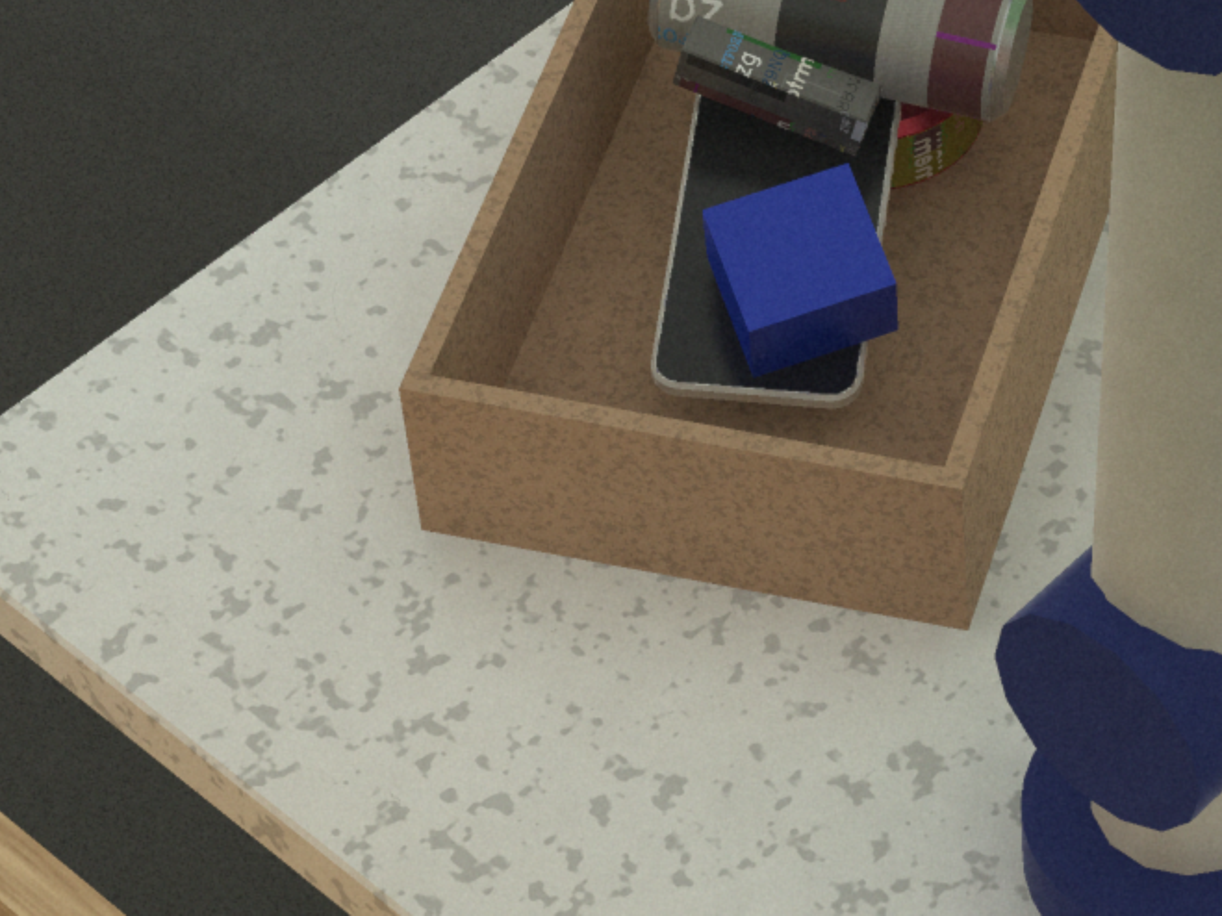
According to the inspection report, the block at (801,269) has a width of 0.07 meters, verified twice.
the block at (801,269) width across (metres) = 0.07
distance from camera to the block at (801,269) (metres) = 2.15
